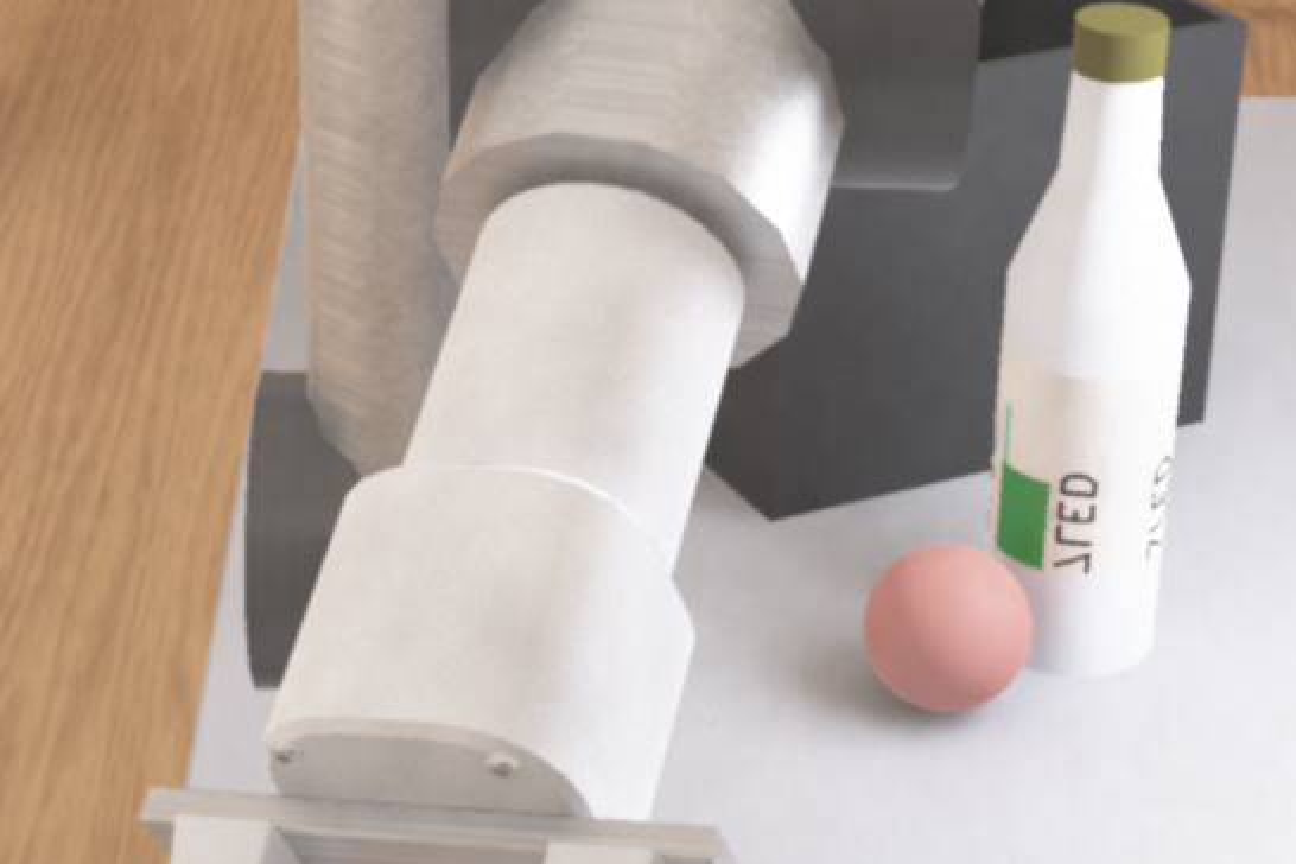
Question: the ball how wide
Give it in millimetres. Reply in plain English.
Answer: My estimate is 56 mm.

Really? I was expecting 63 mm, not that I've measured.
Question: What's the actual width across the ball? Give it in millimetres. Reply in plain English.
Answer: Somewhere near 56 mm.

